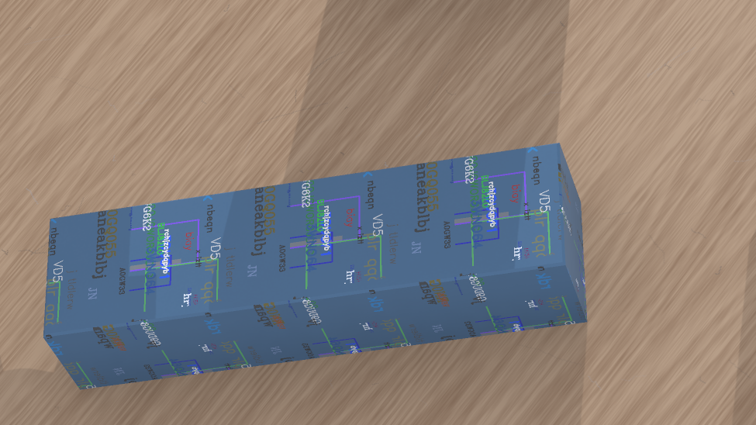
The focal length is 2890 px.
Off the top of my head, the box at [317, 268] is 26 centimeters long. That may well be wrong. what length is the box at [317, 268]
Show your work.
Distance ≈ 96.4 cm
Opposite edges: (45, 302), (581, 231)
Span in the image = sqrt((581 - 45)^2 + (302 - 231)^2) = 541 px
Physical span = distance * span in the image / focal length = 96.4 * 541 / 2890 = 18.0 cm
